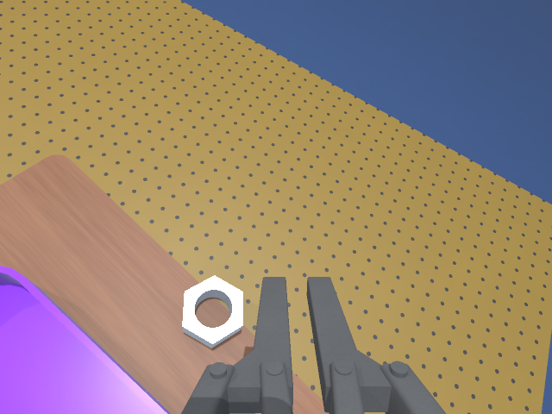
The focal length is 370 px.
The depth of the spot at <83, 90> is 33 centimetres.
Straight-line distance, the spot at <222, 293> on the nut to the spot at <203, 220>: 6.6 centimetres.
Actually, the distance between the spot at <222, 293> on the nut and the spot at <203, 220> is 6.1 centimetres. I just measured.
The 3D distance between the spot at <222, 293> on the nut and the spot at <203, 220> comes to 6.1 centimetres.
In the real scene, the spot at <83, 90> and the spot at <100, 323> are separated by 18.9 centimetres, point to point.
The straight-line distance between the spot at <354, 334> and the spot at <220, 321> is 9.1 centimetres.
